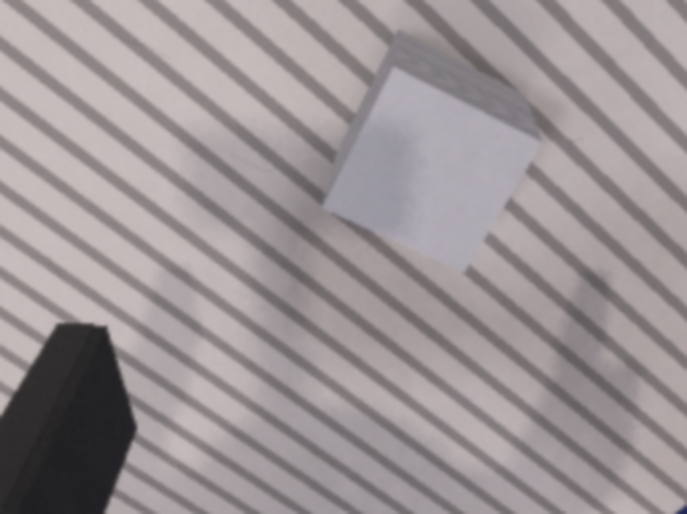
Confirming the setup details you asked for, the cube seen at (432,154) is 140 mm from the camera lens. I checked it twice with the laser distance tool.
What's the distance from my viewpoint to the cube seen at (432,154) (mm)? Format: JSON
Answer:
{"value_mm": 140}
